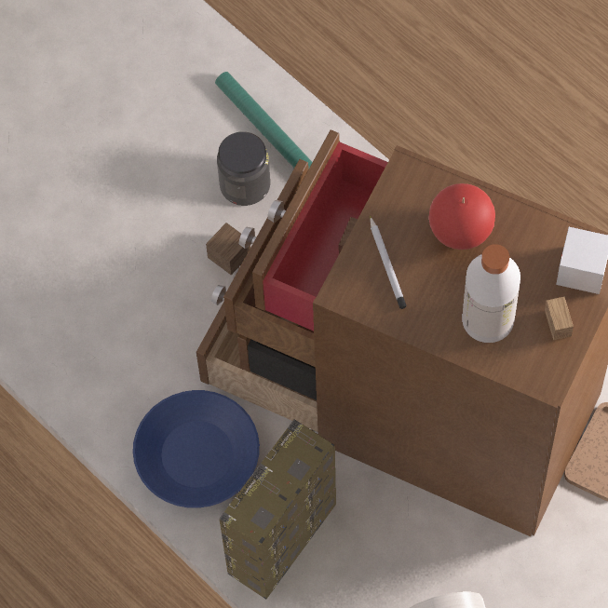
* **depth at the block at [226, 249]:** 3.16 m
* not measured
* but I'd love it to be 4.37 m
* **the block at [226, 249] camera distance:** 3.16 m
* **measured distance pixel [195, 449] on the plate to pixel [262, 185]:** 0.38 m
